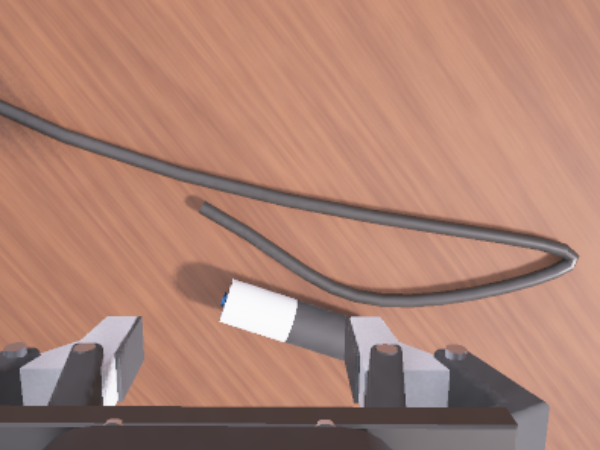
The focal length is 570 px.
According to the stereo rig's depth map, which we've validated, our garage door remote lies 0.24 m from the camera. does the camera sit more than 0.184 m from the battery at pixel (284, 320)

yes

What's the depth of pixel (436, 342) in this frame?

The camera is 0.253 m from pixel (436, 342).

